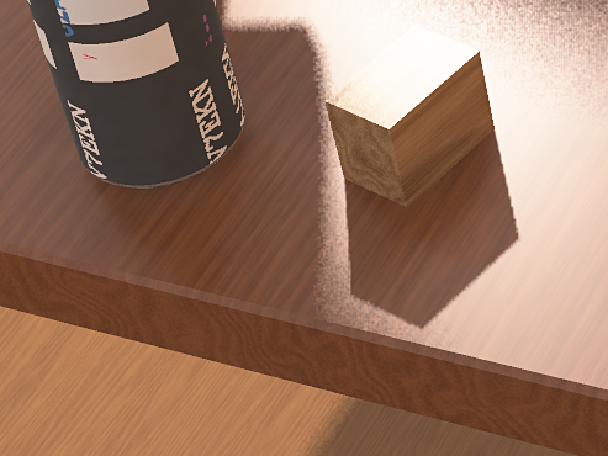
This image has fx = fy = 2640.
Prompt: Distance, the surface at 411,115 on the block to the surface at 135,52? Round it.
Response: about 0.08 m

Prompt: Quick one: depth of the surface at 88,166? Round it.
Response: about 0.8 m

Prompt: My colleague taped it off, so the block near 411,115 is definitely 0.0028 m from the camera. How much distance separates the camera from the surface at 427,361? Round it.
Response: about 0.73 m

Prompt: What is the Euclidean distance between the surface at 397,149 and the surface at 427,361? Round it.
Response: about 0.07 m

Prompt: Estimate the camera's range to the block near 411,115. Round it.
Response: Roughly 0.76 m. The 0.0028 m figure must have the wrong number or unit.

